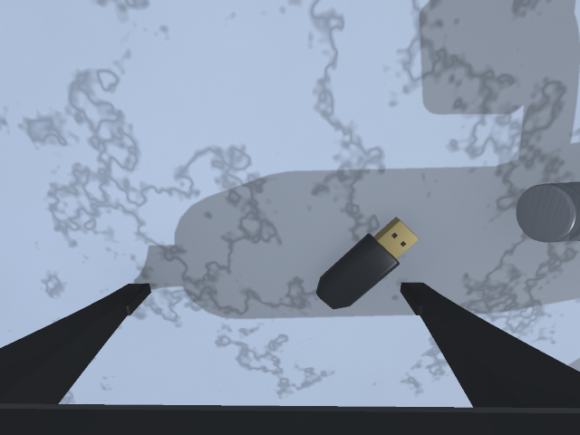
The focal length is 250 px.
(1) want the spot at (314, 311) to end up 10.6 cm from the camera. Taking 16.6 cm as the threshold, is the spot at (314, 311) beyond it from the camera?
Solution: no
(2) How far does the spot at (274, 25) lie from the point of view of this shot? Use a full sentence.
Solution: Measured from the camera, the spot at (274, 25) is 8.3 cm away.
